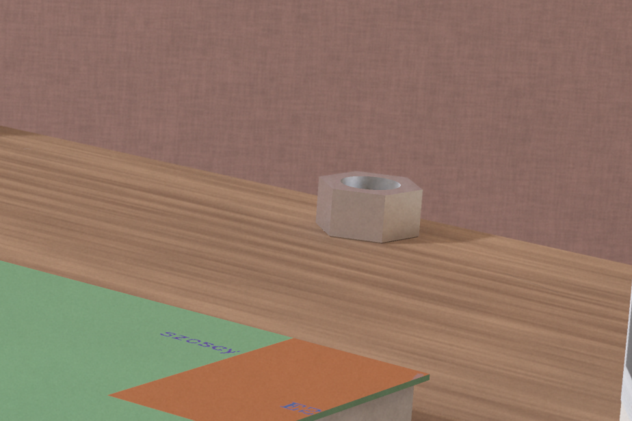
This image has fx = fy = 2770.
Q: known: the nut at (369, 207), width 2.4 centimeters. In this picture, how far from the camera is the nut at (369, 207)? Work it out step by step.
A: True size ~ 2.4 cm (from the question)
Edge pixels: (316, 203), (420, 211)
Size in the image = sqrt((420 - 316)**2 + (211 - 203)**2) = 104 px
Distance from the camera = focal length * true size / size in the image = 2770 * 2.4 / 104 = 63.9 cm
